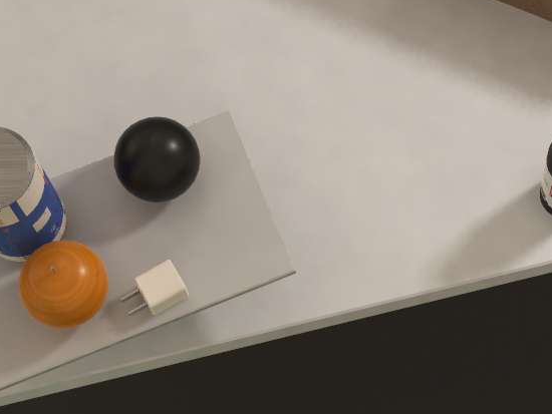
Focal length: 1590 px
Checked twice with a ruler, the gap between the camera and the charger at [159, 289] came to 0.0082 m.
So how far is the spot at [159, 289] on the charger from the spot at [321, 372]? 0.83 m
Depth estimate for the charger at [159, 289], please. That 0.0082 m doesn't fit this picture. I'd estimate 1.22 m.
